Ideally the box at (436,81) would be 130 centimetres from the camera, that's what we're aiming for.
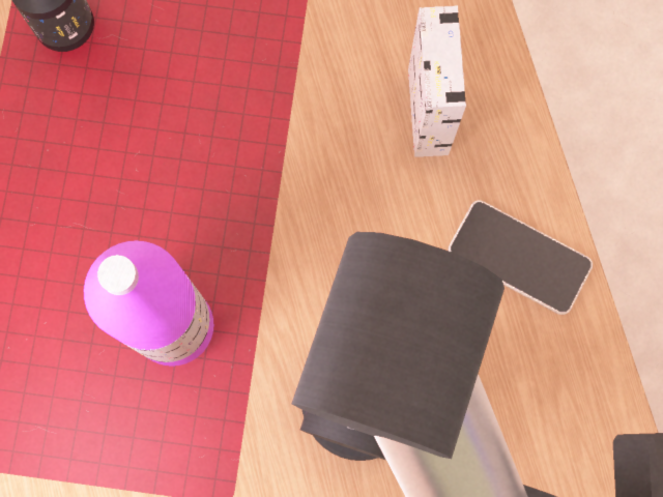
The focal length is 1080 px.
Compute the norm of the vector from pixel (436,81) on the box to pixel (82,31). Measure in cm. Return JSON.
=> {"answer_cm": 42.5}
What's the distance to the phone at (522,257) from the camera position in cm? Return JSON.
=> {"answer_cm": 117.8}
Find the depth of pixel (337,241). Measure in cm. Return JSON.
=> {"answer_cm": 119.1}
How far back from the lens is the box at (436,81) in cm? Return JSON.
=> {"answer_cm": 105.1}
